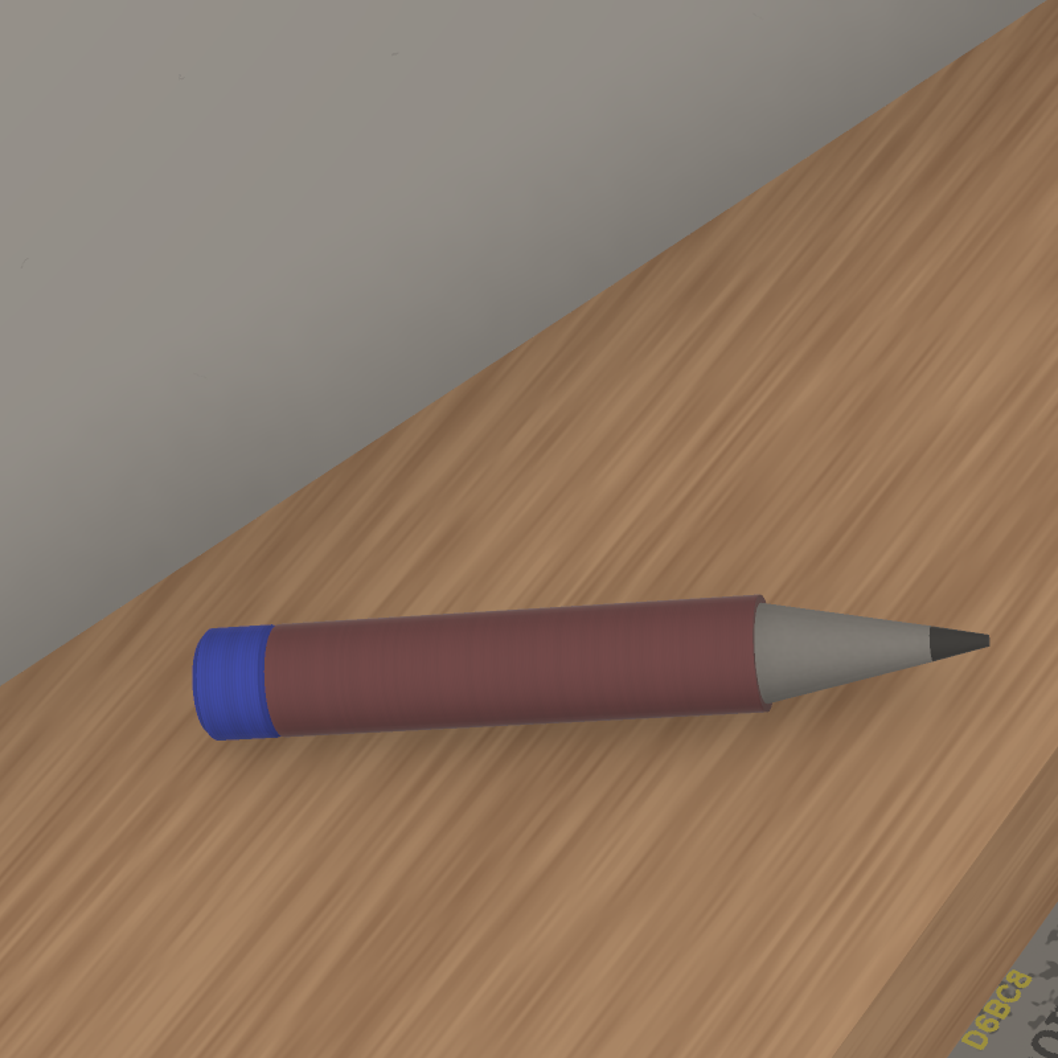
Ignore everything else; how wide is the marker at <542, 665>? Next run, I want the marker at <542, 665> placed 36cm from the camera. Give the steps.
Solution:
Depth ≈ 47.2 cm
Endpoints: (587, 605), (594, 720)
Apparent span = √((594 - 587)² + (720 - 605)²) = 115 px
Focal length ≈ 3610 px
Actual span = depth × apparent span / focal length = 47.2 × 115 / 3610 = 1.5 cm
